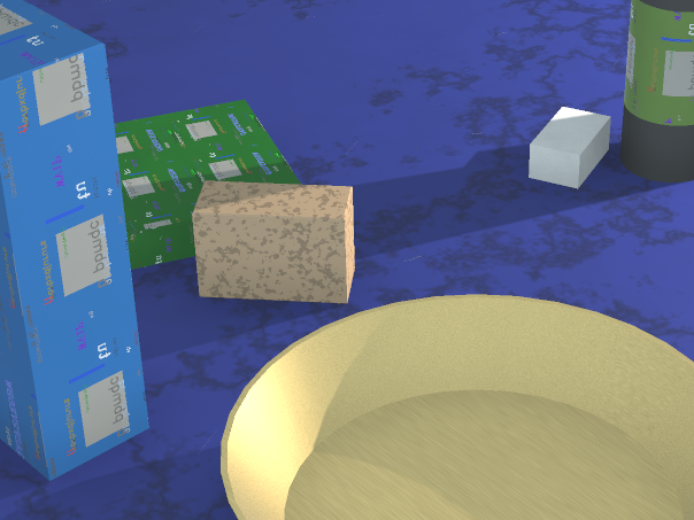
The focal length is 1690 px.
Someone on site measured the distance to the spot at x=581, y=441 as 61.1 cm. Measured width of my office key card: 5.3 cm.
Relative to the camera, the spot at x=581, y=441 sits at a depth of 61.1 cm.
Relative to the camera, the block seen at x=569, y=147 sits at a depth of 76.3 cm.
